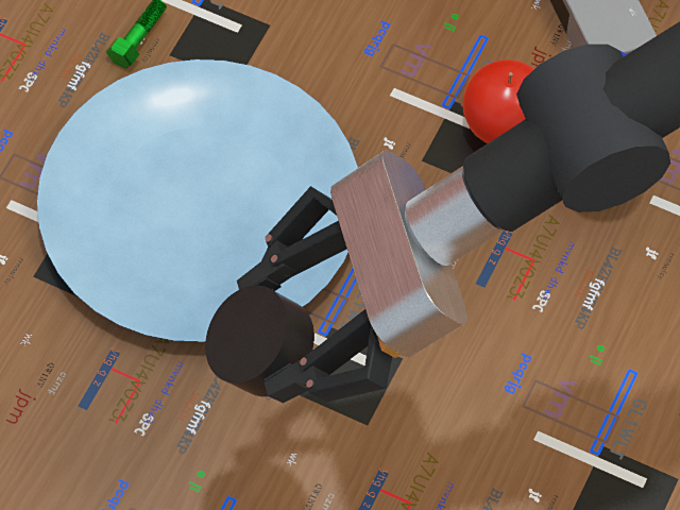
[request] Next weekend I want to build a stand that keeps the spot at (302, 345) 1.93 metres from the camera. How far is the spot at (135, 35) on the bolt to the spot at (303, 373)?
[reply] 0.42 metres
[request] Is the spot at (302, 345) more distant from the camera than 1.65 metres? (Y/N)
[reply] N
